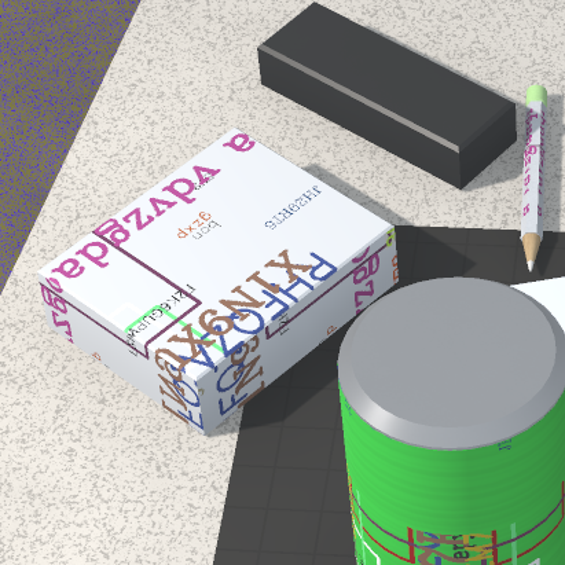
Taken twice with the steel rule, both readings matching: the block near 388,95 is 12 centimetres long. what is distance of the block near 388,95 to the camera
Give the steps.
Actual span ≈ 12.0 cm, as given
Opposite edges: (271, 36), (501, 153)
Apparent span = √((501 - 271)² + (153 - 36)²) = 258 px
Focal length ≈ 2990 px
Depth = focal length × actual span / apparent span = 2990 × 12.0 / 258 = 139.1 cm
